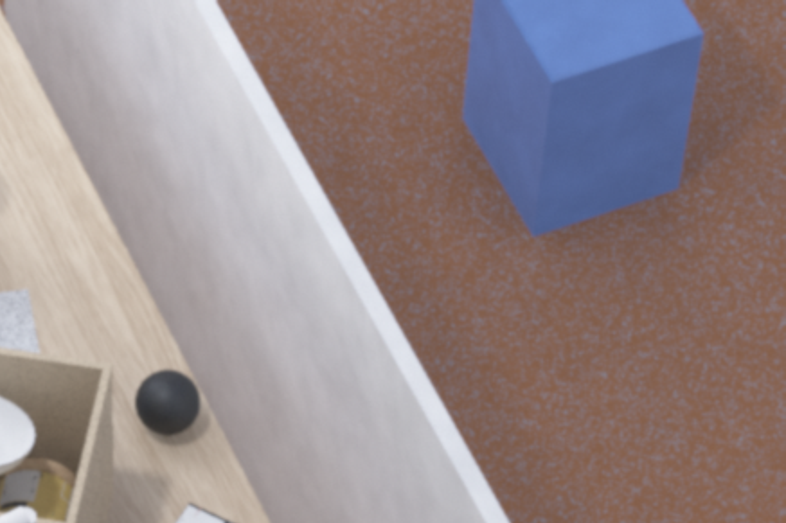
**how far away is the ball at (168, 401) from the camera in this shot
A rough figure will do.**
435 cm

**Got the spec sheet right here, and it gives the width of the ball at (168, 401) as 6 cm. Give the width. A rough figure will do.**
6 cm

